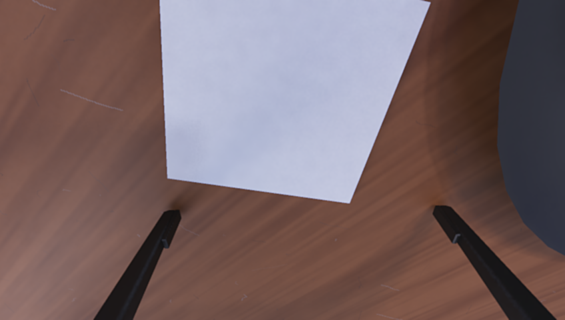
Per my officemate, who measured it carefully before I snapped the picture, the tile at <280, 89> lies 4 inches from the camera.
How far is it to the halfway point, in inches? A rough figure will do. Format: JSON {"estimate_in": 2}
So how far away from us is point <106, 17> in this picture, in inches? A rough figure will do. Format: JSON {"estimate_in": 4}
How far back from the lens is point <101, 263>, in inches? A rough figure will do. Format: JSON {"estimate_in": 6}
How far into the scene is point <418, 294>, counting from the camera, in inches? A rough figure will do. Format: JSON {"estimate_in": 7}
